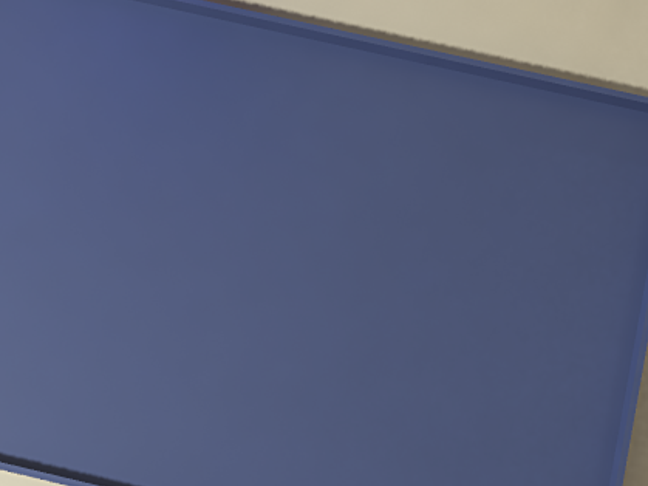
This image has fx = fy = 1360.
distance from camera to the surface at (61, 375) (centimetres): 42
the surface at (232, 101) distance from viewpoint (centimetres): 44
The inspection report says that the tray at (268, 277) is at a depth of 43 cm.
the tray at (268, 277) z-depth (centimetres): 43
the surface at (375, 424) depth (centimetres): 42
